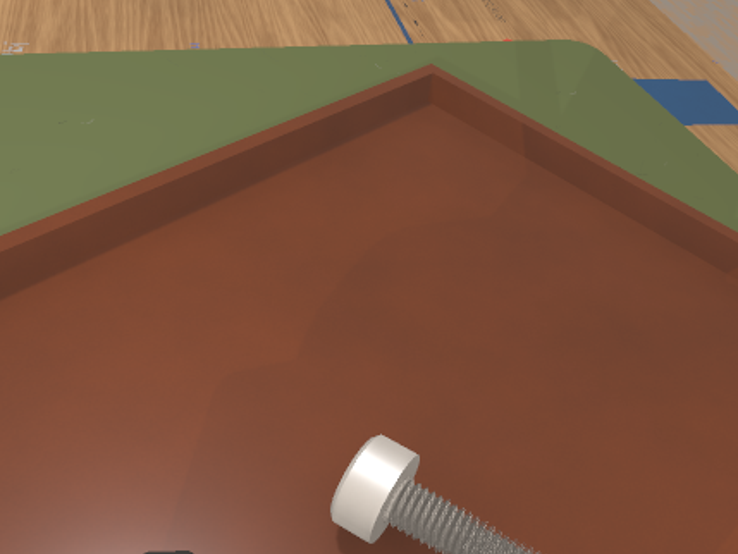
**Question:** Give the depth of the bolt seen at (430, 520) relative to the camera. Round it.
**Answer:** 16 centimeters.

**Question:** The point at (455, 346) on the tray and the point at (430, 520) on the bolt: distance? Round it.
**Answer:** 7 centimeters.

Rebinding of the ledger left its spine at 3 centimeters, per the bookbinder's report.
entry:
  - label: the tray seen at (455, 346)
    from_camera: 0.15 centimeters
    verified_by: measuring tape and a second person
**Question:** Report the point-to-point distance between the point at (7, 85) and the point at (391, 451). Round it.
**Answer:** 23 centimeters.

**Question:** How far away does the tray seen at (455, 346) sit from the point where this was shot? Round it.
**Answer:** It looks closer to 22 centimeters, so I'd double-check that 0.15 centimeters.

